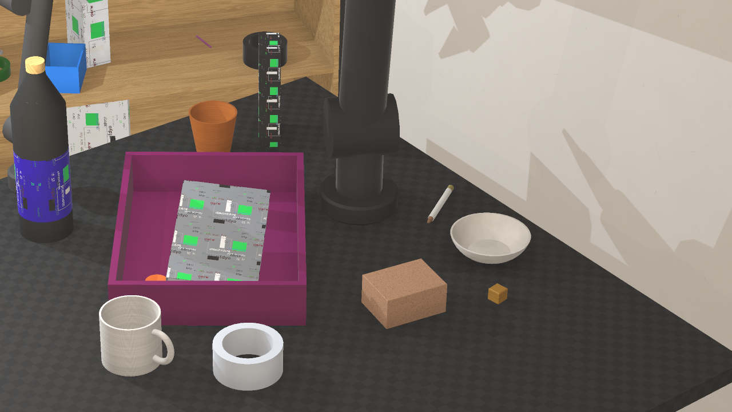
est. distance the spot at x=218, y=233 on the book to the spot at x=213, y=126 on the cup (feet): 1
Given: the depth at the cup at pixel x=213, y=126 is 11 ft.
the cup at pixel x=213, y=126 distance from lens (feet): 11
